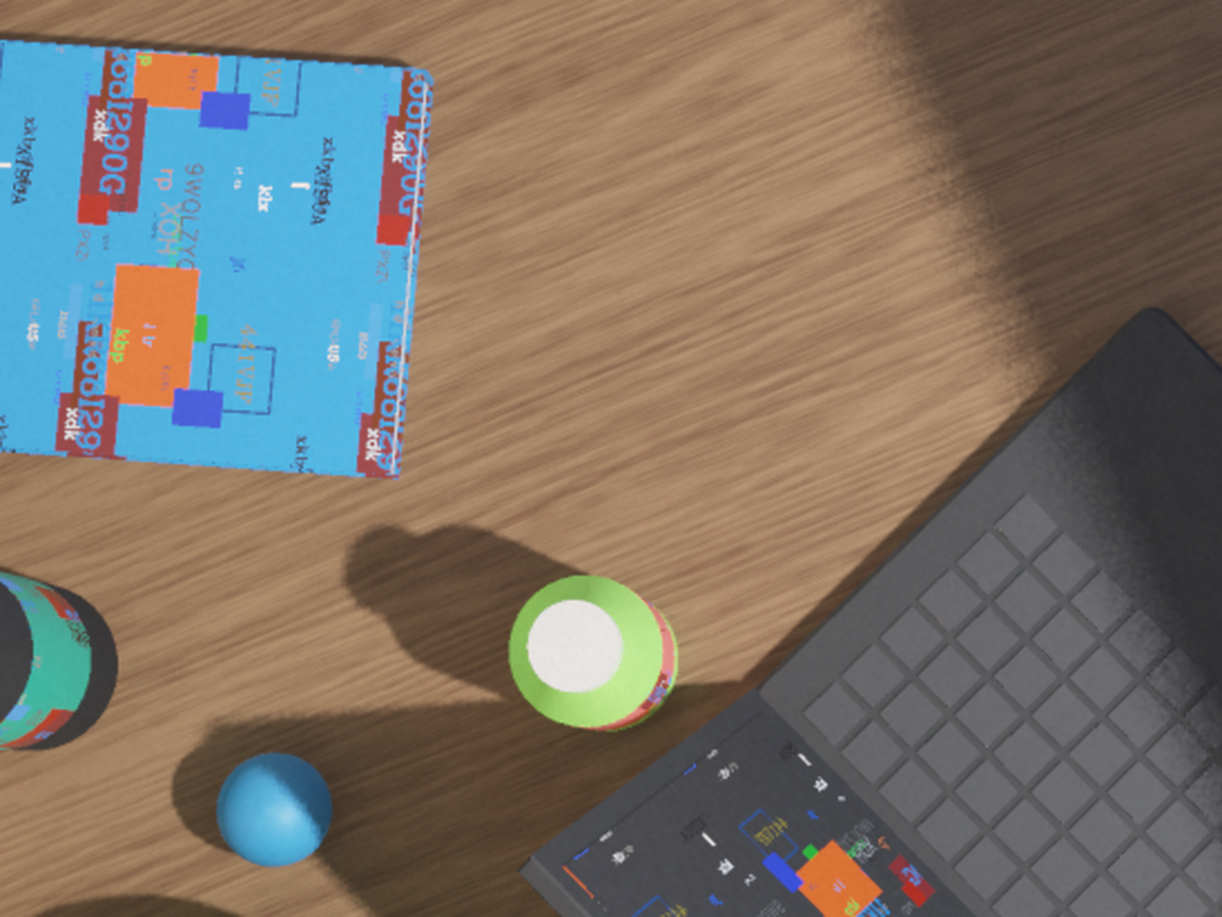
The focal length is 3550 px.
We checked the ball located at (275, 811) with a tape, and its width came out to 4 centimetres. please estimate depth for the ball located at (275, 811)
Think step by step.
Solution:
True size ≈ 4.0 cm, as given
Endpoints: (235, 848), (312, 771)
Apparent size = √((312 − 235)² + (848 − 771)²) = 109 px
Depth = focal length × true size / apparent size = 3550 × 4.0 / 109 = 130.3 cm
